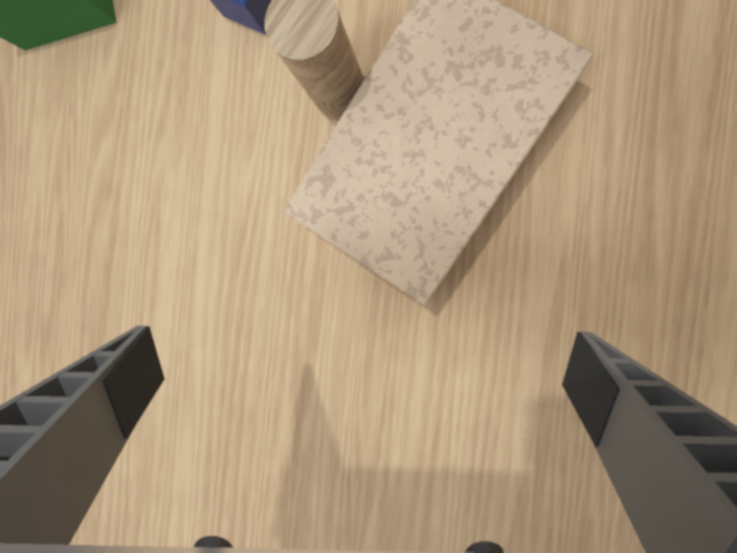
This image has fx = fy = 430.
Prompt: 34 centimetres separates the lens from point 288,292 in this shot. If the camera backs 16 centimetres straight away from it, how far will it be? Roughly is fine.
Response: That comes to 50 centimetres.

